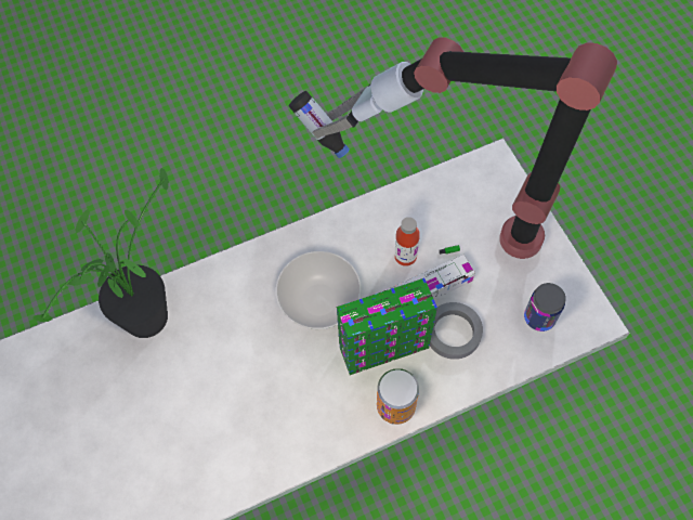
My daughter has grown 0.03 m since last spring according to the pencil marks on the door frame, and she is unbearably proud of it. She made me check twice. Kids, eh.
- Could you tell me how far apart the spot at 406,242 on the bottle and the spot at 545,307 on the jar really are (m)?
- 0.29 m.
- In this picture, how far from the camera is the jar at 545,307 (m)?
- 1.54 m.
